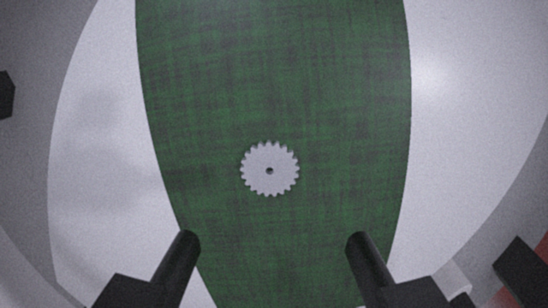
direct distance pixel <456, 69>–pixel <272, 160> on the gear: 21.1 cm
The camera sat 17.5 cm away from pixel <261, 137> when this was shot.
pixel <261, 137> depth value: 17.5 cm
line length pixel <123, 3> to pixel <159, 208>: 21 cm
